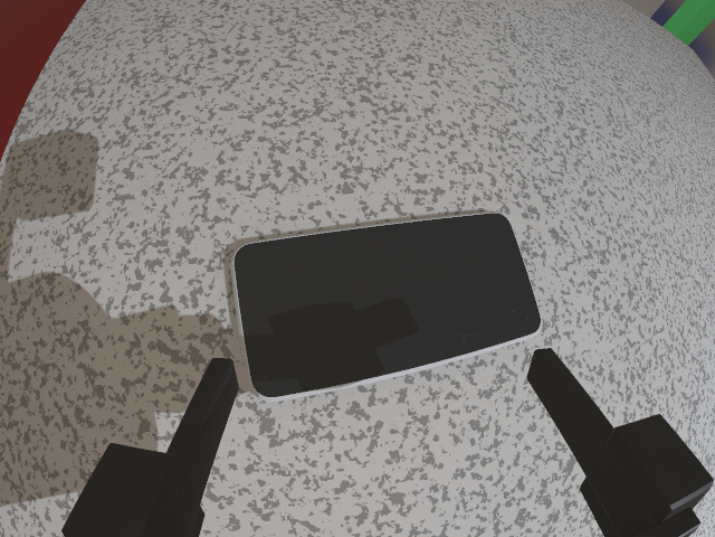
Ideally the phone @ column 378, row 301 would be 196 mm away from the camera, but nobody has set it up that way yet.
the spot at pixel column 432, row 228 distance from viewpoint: 181 mm
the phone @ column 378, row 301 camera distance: 163 mm
